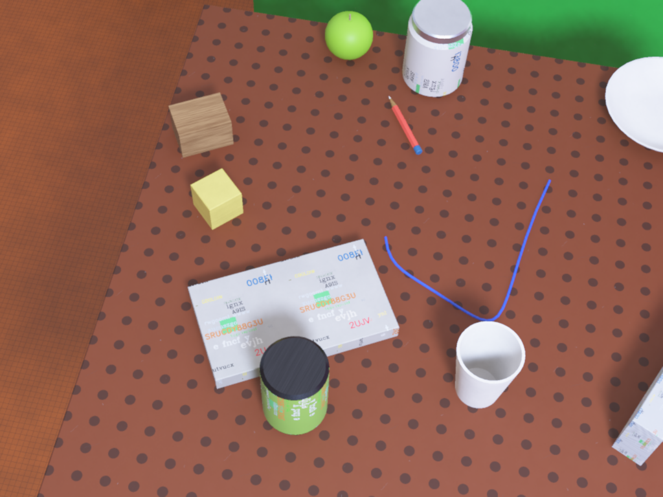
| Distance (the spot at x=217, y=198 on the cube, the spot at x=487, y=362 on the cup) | 38.4 cm |
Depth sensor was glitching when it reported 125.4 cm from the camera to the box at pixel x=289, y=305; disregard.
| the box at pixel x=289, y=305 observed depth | 118.8 cm |
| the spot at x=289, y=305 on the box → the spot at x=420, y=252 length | 18.7 cm |
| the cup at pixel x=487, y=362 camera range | 116.1 cm |
